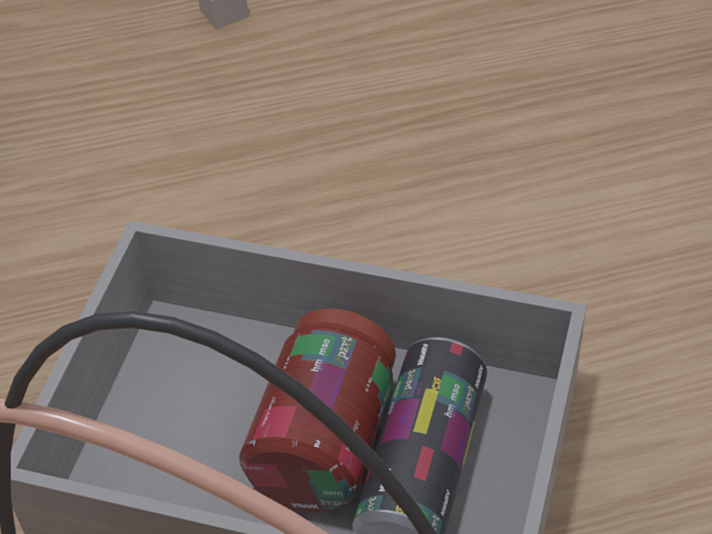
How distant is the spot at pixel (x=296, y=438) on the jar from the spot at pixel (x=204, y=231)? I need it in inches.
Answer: 10 inches
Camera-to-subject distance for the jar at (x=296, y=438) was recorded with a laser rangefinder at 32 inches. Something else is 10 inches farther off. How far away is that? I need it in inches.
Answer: 42 inches
